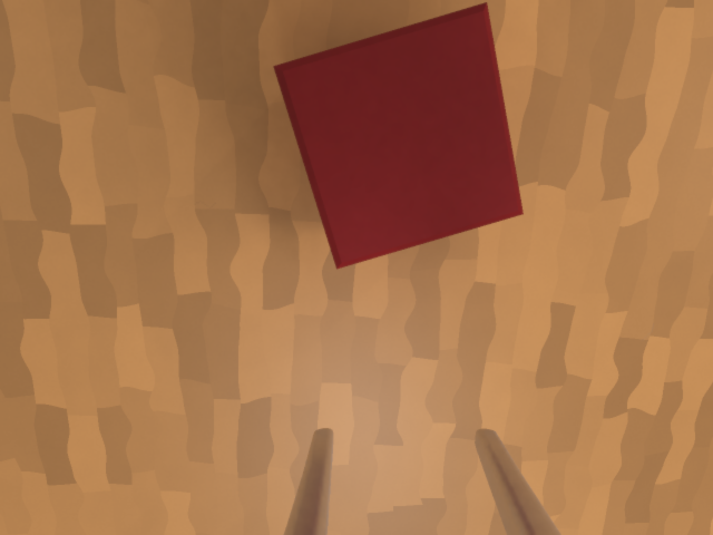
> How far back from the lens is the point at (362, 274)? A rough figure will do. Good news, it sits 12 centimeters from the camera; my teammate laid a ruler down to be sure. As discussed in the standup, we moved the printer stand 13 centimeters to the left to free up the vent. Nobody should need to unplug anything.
12 centimeters
